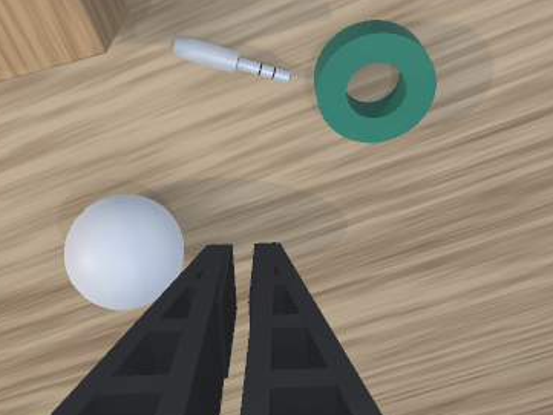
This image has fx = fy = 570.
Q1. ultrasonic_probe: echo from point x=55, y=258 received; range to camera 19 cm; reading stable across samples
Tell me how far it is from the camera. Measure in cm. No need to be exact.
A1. 19 cm

